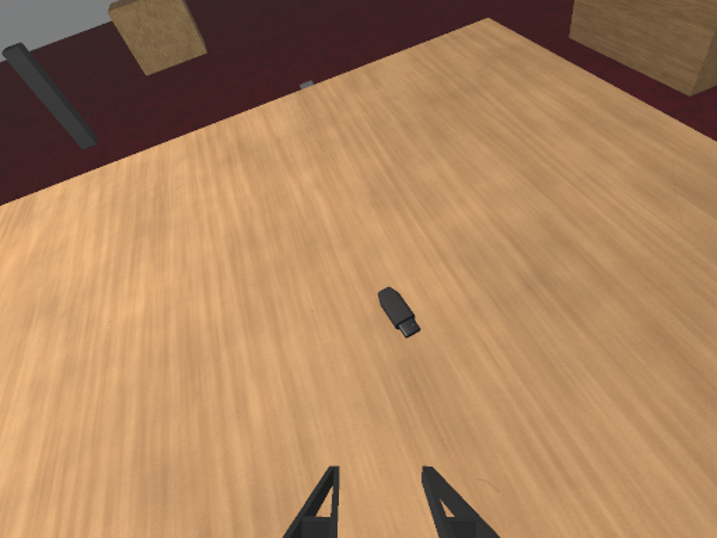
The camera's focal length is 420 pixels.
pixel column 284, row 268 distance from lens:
24 centimetres.
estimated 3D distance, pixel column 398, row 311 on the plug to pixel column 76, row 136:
243 centimetres.
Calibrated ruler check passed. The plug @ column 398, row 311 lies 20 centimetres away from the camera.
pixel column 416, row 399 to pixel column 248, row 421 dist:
8 centimetres.
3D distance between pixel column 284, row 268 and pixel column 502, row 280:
12 centimetres.
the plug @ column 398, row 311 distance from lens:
20 centimetres.
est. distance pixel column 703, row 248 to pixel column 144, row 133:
239 centimetres.
